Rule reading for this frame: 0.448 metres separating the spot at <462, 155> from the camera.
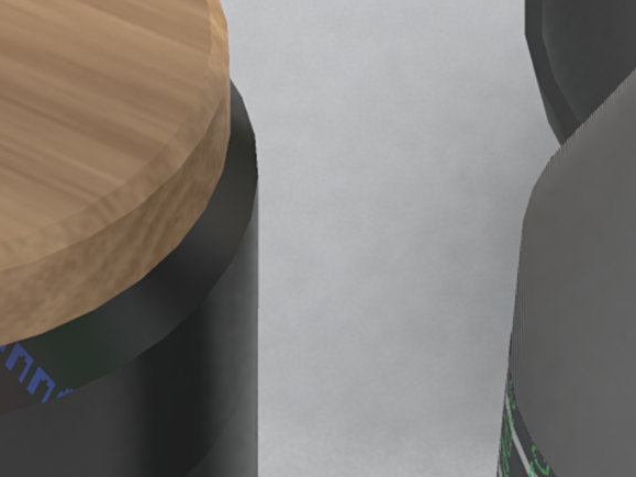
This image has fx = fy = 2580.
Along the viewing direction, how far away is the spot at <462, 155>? 0.448 metres
